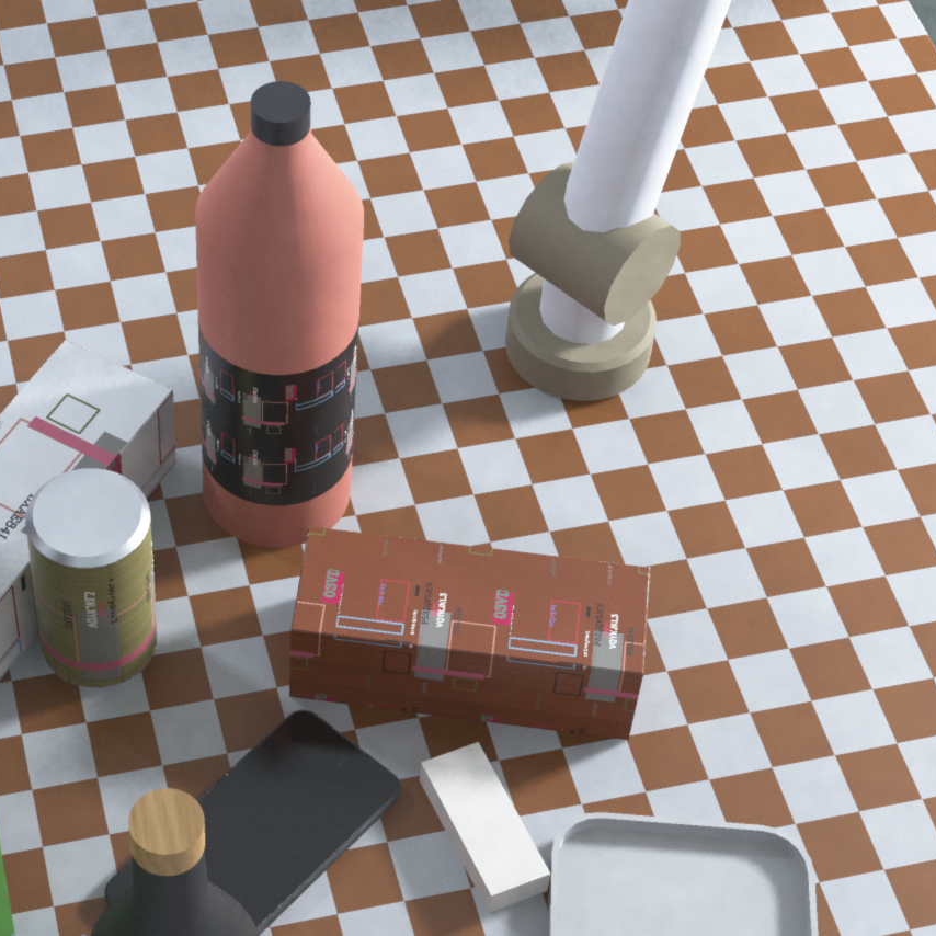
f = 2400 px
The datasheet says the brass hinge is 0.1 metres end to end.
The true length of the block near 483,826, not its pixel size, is 0.1 metres.
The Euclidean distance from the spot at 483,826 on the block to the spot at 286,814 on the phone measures 0.1 metres.
